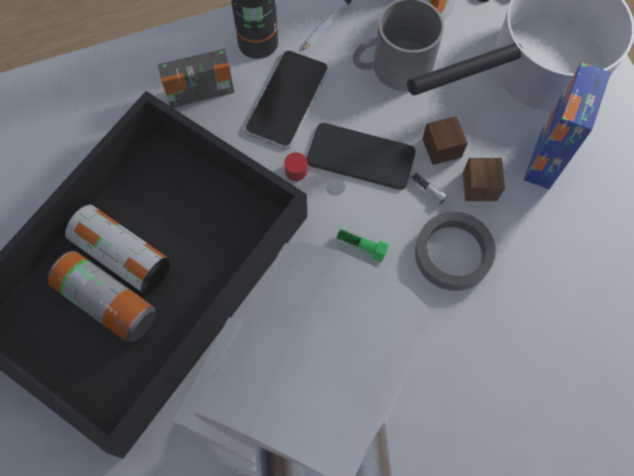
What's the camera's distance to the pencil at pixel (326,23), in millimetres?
1094
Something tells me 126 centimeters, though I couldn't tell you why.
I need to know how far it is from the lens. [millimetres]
1094
